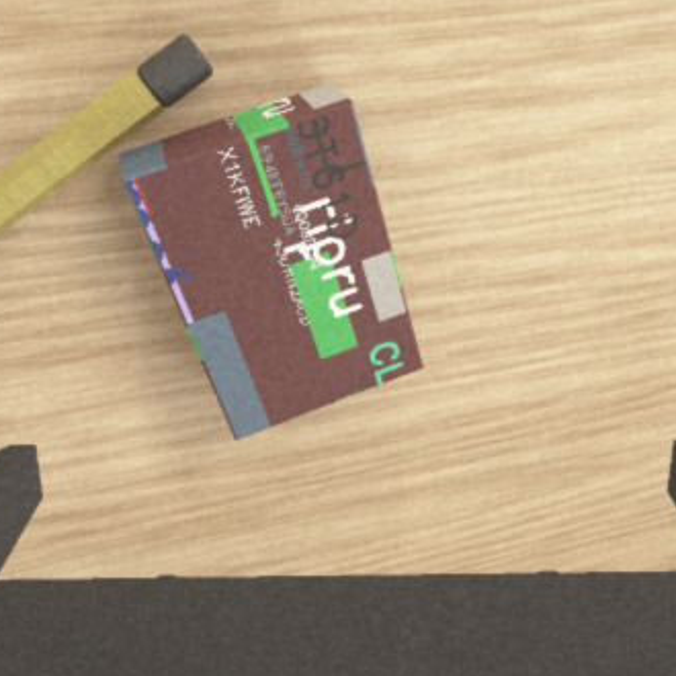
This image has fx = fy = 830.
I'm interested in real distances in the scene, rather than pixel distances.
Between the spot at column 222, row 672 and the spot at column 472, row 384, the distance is 19.9 cm.
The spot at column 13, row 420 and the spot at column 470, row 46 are 15.1 cm apart.
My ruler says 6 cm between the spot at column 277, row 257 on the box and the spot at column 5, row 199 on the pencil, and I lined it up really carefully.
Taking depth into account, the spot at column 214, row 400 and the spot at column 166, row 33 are 9.6 cm apart.
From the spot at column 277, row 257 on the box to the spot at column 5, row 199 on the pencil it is 6 cm.
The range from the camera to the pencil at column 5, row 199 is 18.4 cm.
